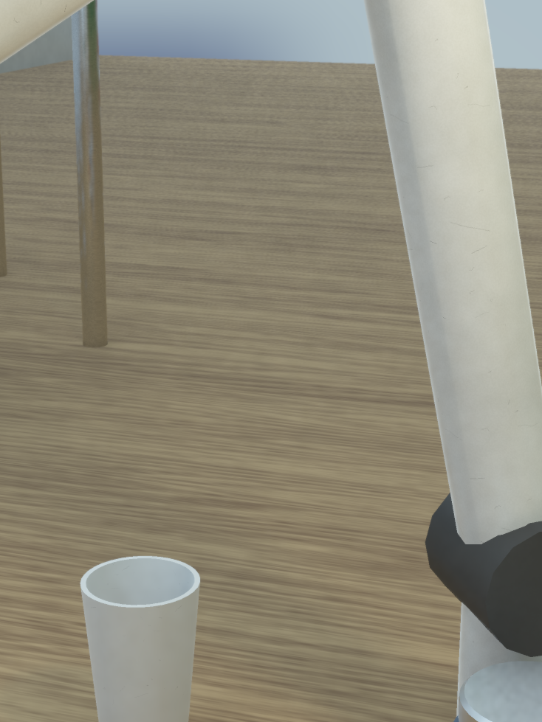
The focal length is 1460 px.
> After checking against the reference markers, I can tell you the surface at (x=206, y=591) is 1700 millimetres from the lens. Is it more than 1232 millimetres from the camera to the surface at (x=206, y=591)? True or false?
True
